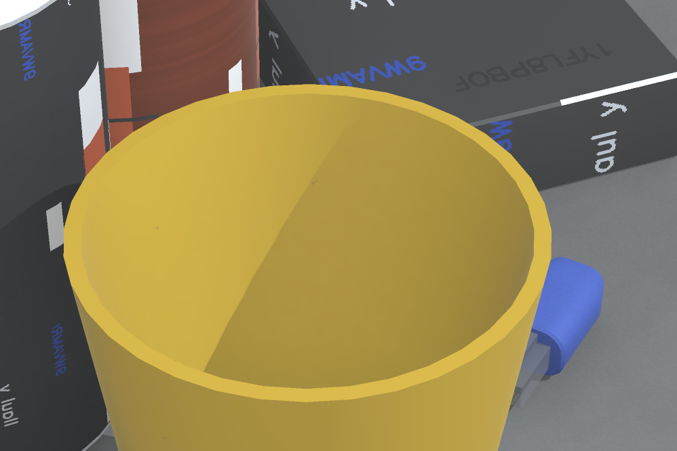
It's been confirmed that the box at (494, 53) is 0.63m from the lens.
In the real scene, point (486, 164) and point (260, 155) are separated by 0.05m, point to point.
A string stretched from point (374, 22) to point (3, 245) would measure 0.19m.
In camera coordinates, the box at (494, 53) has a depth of 0.63m.
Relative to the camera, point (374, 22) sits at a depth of 0.64m.
